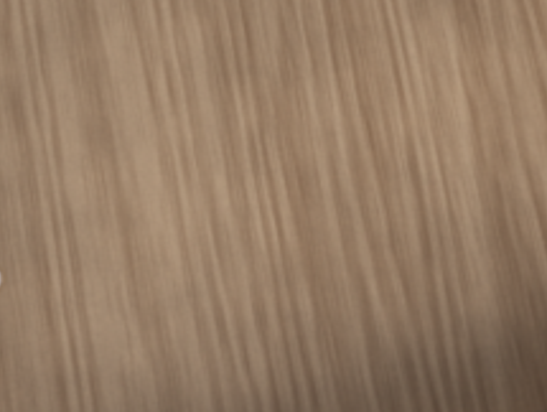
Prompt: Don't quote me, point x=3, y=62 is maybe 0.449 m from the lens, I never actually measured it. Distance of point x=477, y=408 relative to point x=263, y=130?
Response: Approximately 0.113 m

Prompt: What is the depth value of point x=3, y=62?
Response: Approximately 0.377 m

